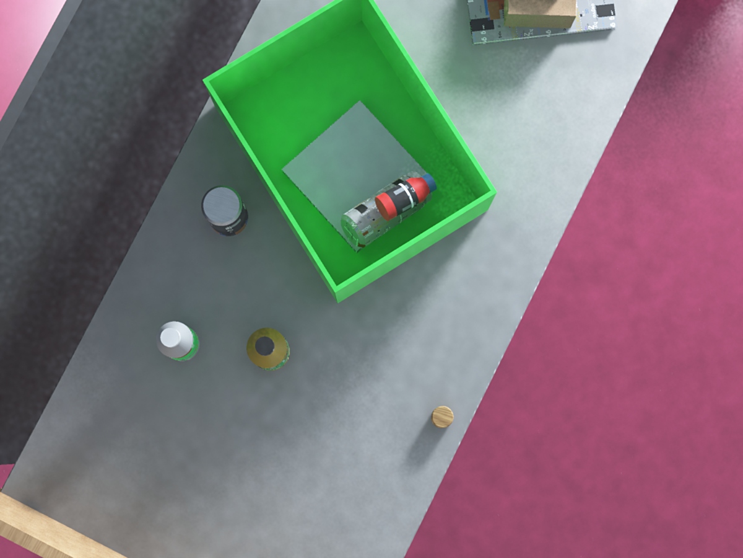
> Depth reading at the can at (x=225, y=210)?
The z-distance from the camera to the can at (x=225, y=210) is 223 cm.
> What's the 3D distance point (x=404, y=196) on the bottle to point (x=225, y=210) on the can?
Taking depth into account, point (x=404, y=196) on the bottle and point (x=225, y=210) on the can are 29 cm apart.
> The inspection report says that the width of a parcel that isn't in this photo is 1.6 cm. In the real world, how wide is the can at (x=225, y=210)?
The physical width of the can at (x=225, y=210) comes out to 6 cm.
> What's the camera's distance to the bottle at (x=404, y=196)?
The distance from the camera to the bottle at (x=404, y=196) is 222 cm.
